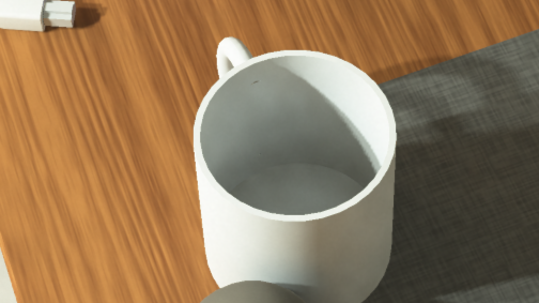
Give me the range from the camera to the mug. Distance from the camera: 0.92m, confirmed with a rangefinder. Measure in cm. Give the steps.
Depth: about 92.0 cm (as stated)
Answer: 92.0 cm
